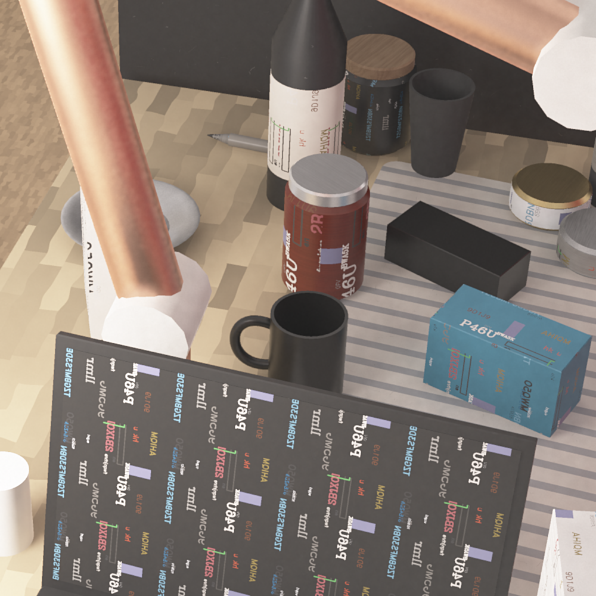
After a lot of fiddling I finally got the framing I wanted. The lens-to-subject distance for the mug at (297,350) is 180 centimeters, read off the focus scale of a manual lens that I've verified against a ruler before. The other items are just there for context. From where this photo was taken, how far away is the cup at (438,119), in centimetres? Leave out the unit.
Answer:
216.9
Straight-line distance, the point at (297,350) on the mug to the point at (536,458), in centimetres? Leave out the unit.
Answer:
28.3
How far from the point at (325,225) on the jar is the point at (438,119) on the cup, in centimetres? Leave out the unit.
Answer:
31.6
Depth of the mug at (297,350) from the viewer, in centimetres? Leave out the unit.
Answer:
180
